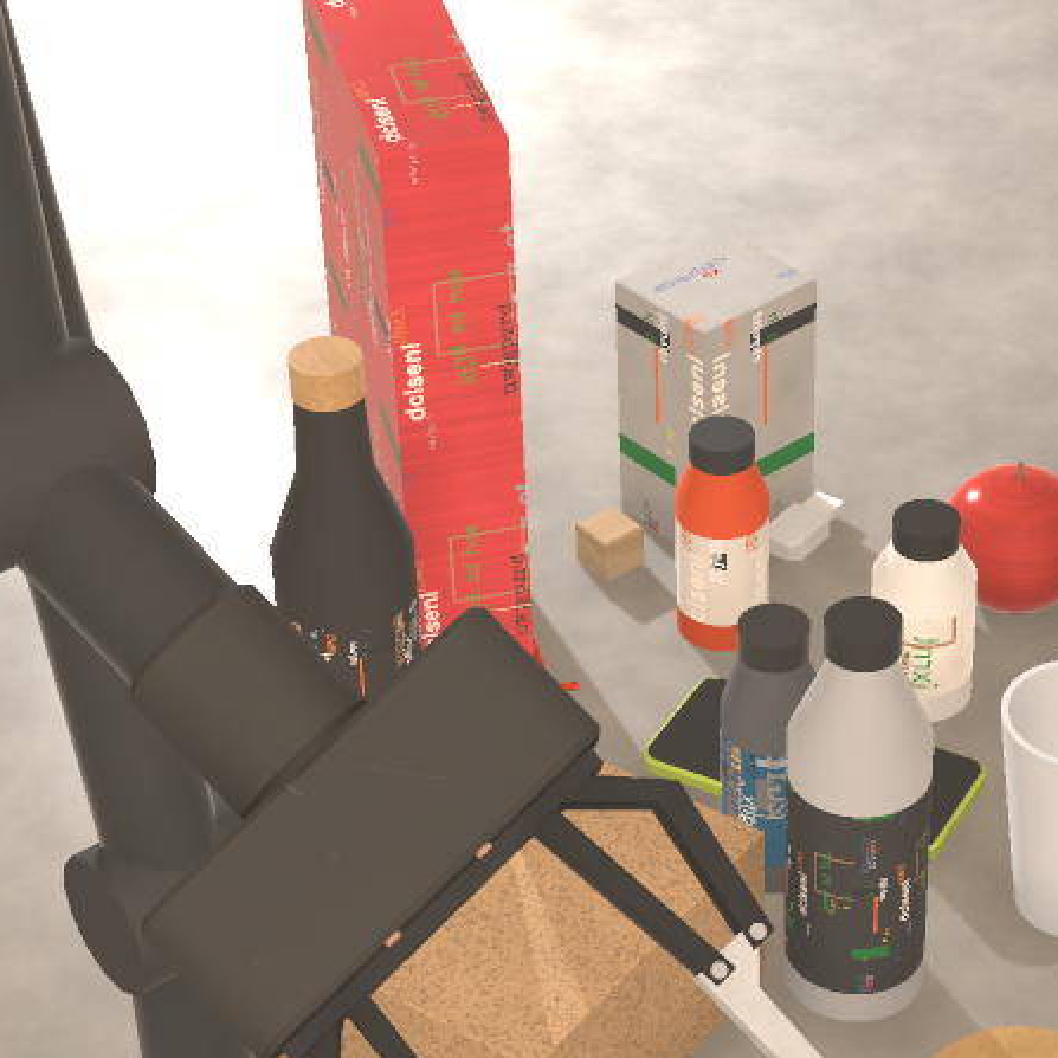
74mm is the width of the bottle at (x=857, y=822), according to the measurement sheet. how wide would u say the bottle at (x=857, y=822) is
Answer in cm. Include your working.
Physical span ~ 7.4 cm (given)
Answer: 7.4 cm
